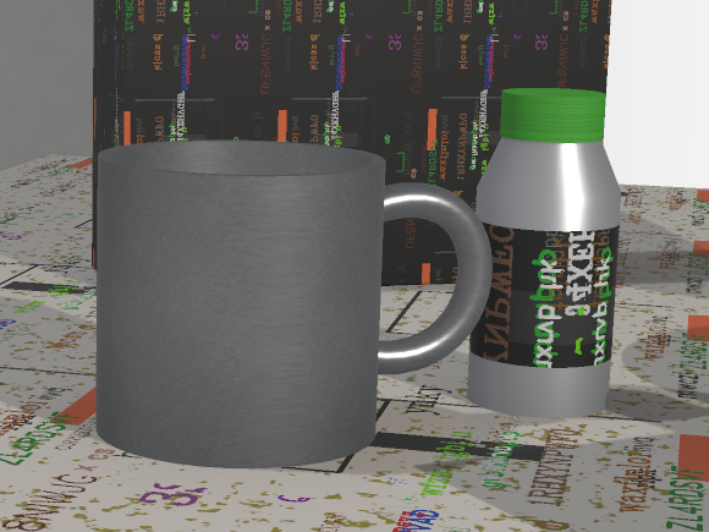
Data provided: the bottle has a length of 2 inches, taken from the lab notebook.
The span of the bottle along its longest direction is 2 inches.
